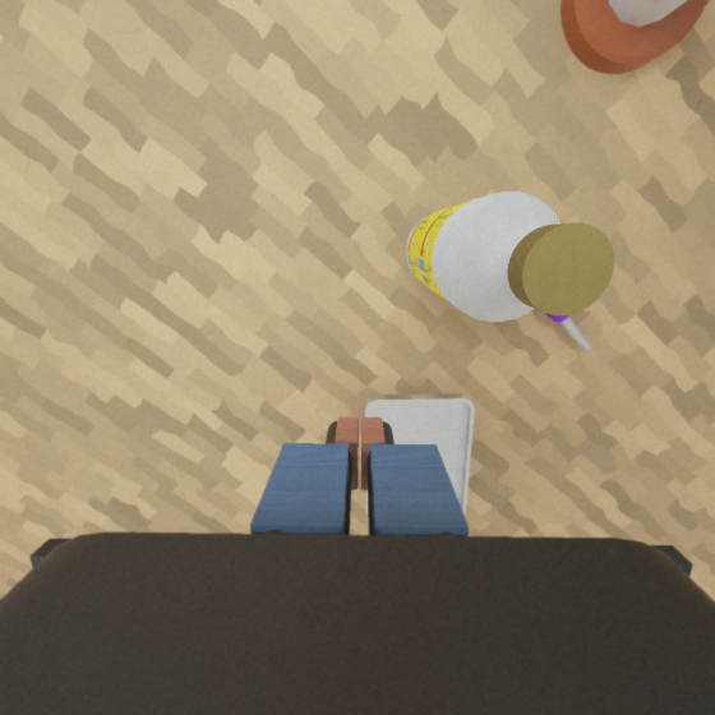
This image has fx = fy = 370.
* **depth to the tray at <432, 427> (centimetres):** 35.5
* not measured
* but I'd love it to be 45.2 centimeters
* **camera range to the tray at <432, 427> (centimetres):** 35.5
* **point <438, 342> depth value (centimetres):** 33.2
